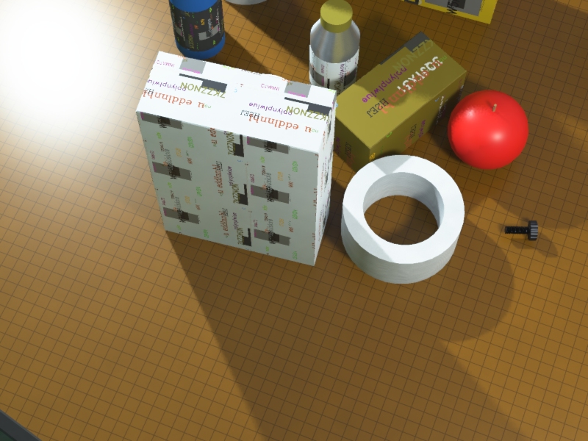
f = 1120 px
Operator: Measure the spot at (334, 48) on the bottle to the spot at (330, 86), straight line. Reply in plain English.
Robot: The Euclidean distance from the spot at (334, 48) on the bottle to the spot at (330, 86) measures 6.2 cm.
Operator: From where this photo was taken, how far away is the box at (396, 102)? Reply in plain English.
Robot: The depth of the box at (396, 102) is 106.6 cm.
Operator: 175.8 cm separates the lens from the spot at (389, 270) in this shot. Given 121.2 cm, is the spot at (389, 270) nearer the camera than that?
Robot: No.
